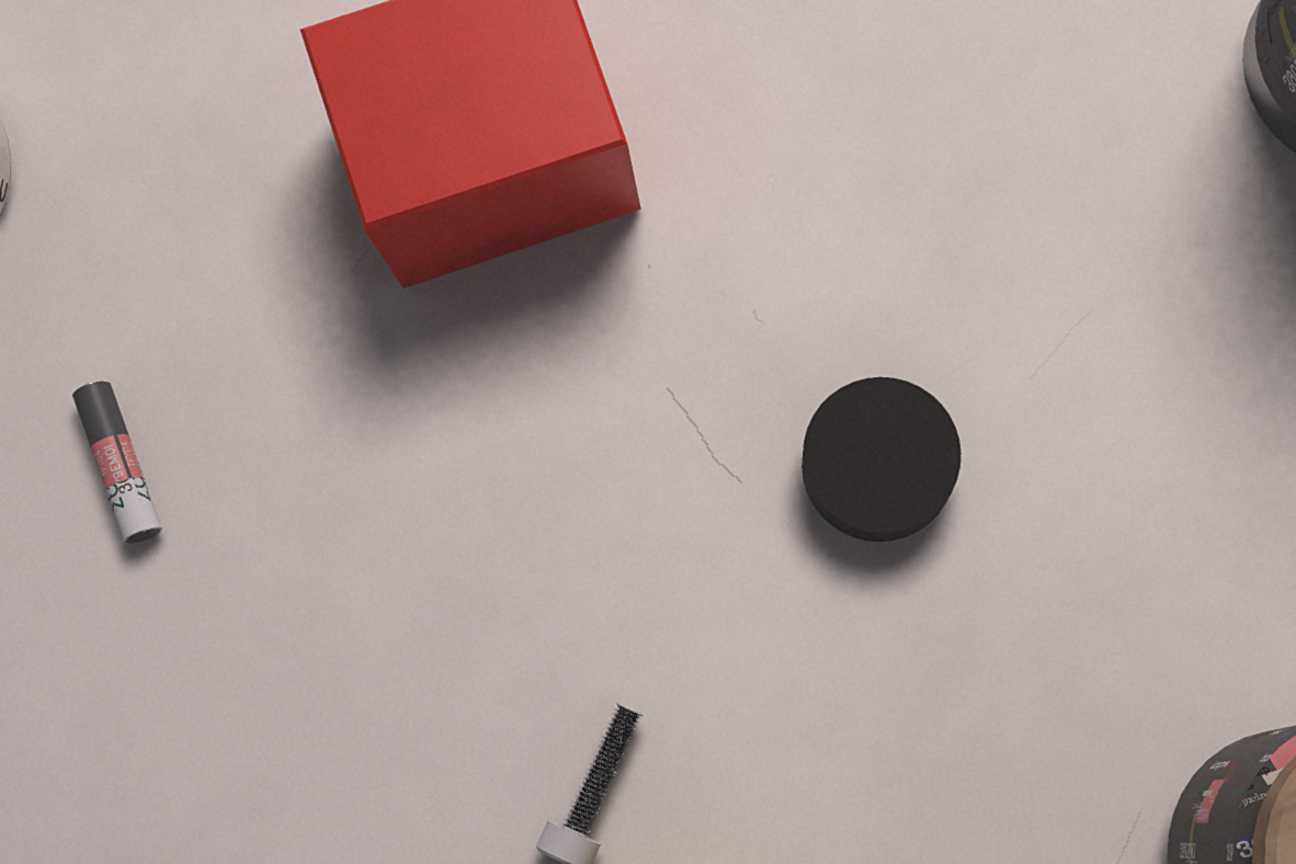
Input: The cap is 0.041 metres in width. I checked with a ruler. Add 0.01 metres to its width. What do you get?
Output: It works out to 0.051 metres.
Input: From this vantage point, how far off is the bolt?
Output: It's 0.497 metres away.
